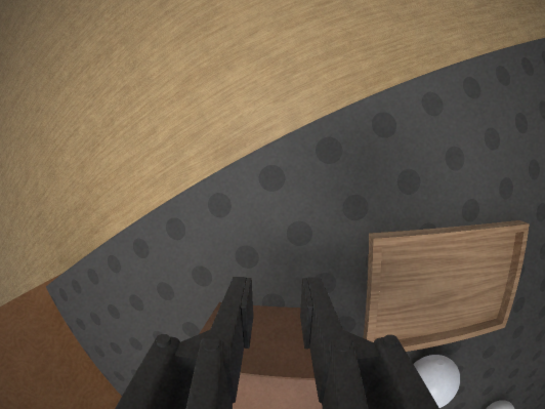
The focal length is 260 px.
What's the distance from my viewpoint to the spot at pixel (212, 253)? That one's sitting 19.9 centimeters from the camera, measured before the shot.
19.9 centimeters.
